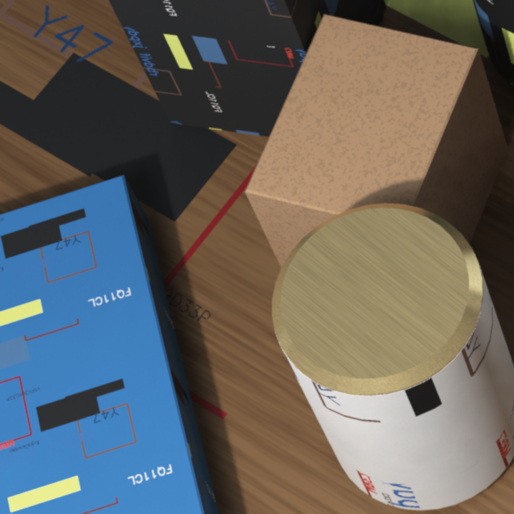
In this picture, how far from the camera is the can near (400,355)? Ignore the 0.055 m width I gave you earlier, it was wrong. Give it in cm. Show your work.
True size ≈ 7.1 cm
Edges: (307, 398), (496, 317)
Size in pixels = sqrt((496 - 307)^2 + (398 - 317)^2) = 206 px
Focal length ≈ 2640 px
Distance from the camera = focal length * true size / size in pixels = 2640 * 7.1 / 206 = 91.0 cm
